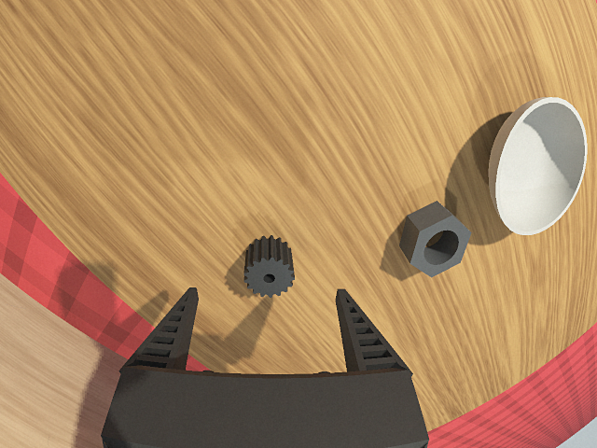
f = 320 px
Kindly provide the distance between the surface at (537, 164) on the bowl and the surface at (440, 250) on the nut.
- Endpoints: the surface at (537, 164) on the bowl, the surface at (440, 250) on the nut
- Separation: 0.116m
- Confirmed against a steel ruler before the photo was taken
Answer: Straight line: 0.116m.
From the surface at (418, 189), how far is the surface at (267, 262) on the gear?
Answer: 0.12m
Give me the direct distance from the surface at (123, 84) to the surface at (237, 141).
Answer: Straight line: 0.084m.
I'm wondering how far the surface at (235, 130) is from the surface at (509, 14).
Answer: I get 0.219m.
